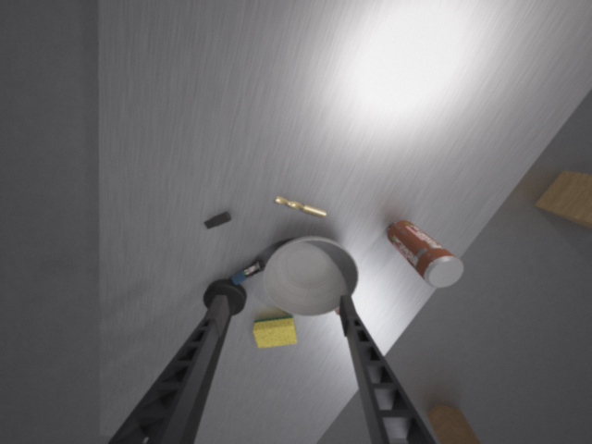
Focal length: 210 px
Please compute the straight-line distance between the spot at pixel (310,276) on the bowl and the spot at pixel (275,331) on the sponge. 15.5cm
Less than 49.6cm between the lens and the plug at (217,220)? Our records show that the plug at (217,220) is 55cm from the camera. nope
